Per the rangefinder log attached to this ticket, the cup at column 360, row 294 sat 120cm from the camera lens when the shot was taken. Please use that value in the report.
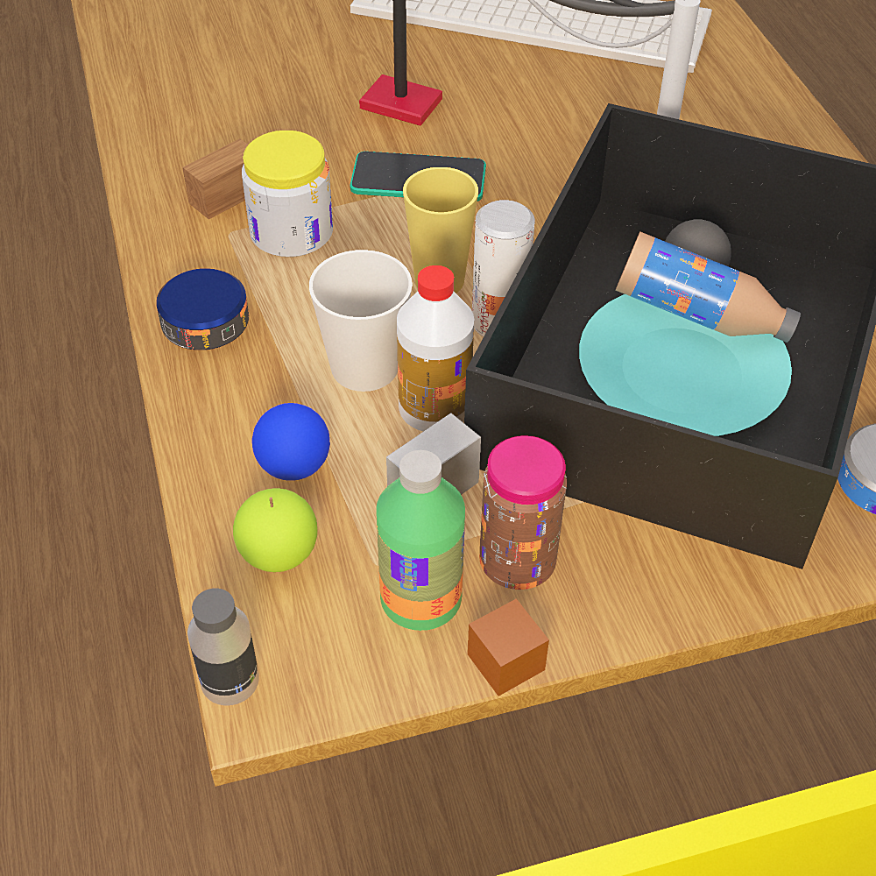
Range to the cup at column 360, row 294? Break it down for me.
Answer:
Distance from the camera = 120.0 cm (your figure)
No estimate is needed, so the answer is 120.0 cm.
